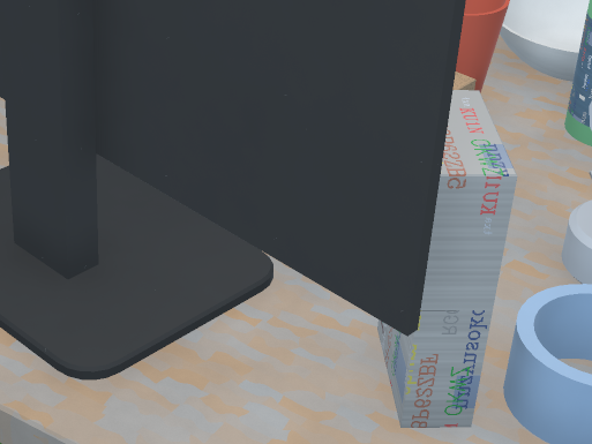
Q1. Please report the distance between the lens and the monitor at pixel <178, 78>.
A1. 71.8 centimetres

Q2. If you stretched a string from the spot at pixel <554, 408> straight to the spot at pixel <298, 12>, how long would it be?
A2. 26.2 centimetres

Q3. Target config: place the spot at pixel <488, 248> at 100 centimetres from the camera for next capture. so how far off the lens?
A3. 68.3 centimetres

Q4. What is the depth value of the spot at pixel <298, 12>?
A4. 63.7 centimetres

